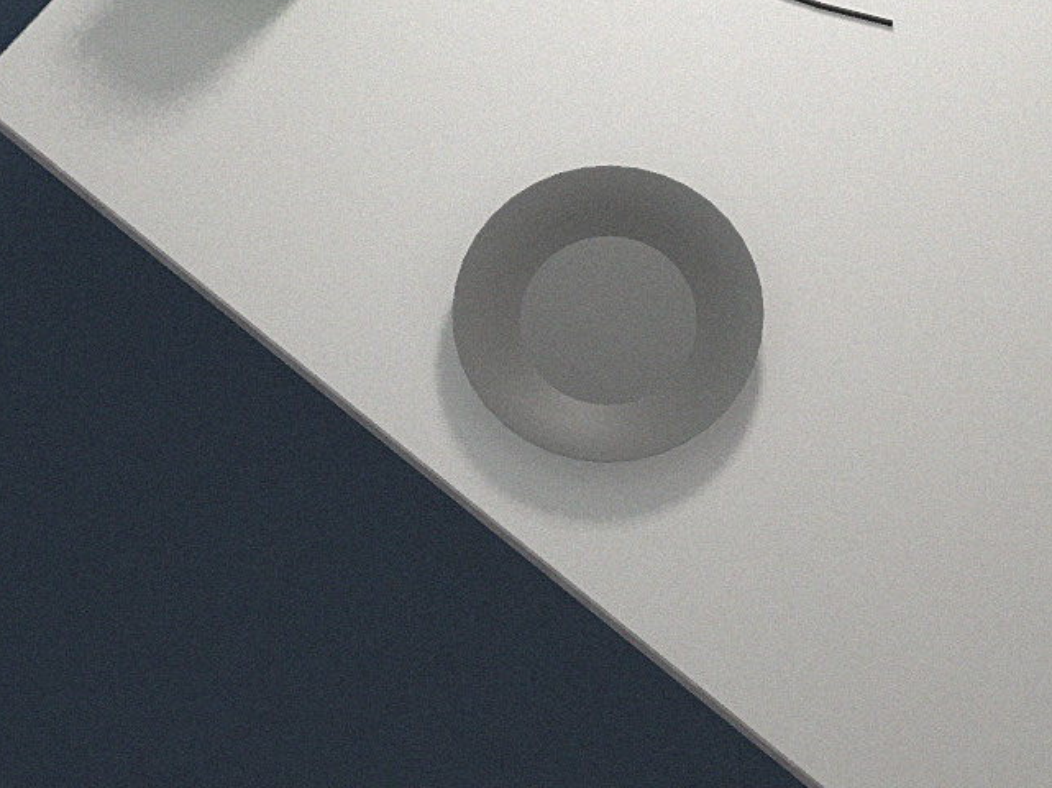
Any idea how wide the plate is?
0.21m

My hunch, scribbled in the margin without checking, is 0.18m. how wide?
0.21m

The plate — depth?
2.83m

